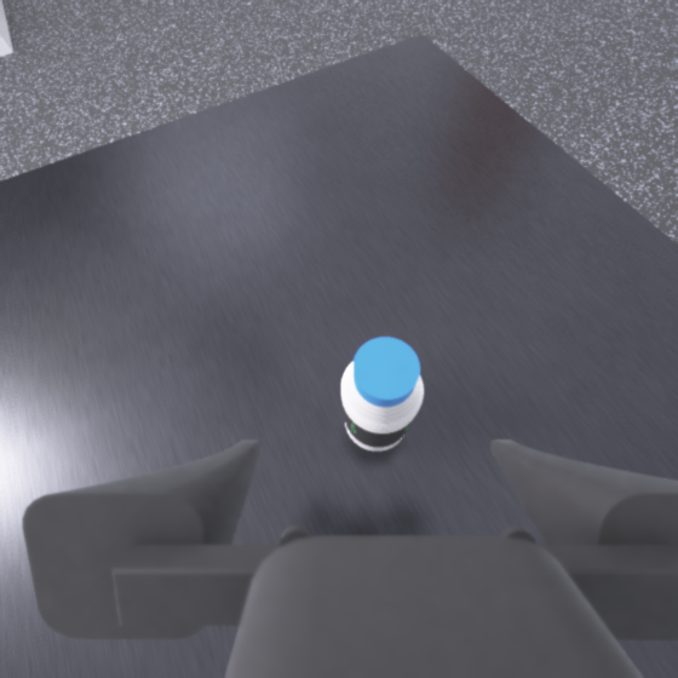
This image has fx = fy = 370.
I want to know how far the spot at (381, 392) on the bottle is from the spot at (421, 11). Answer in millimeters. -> 2431 mm
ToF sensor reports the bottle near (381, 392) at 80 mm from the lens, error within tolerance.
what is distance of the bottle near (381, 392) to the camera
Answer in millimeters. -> 80 mm
